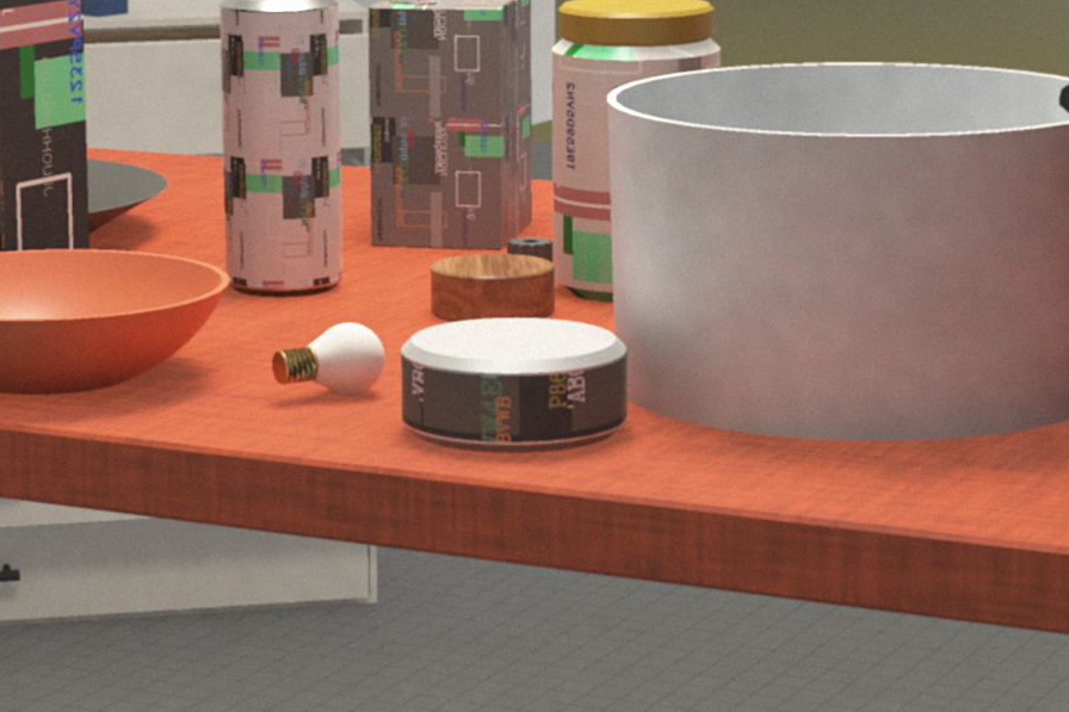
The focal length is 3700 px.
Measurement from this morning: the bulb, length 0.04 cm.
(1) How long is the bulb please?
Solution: It looks closer to 0.04 m, so I'd double-check that 0.04 cm.
